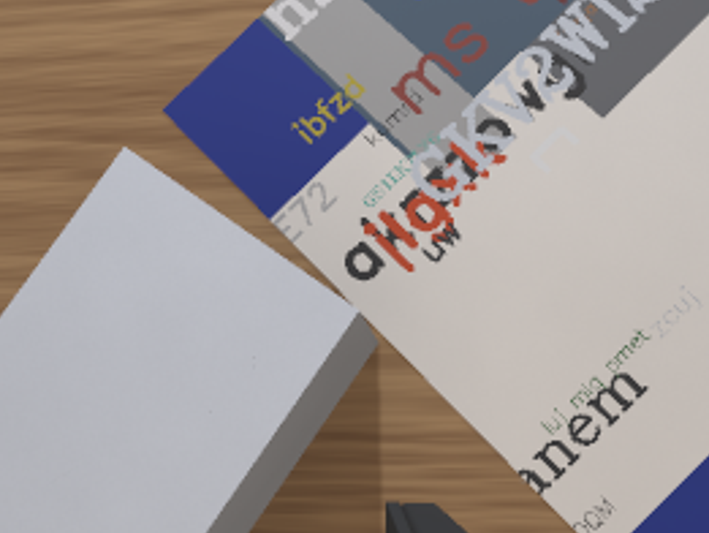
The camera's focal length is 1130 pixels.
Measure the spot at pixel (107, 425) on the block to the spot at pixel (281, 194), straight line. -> Approx. 3.3 inches
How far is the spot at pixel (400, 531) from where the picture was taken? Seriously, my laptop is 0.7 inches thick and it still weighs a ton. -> Approx. 5.2 inches
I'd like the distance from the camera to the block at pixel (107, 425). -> Approx. 7.6 inches
